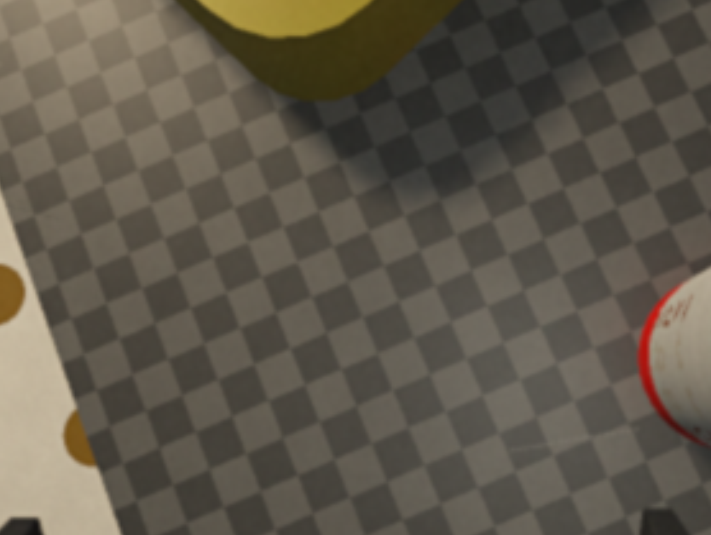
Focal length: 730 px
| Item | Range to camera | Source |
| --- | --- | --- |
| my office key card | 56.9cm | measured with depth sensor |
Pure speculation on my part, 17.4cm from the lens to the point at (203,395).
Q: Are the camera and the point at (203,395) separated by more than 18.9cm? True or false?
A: true
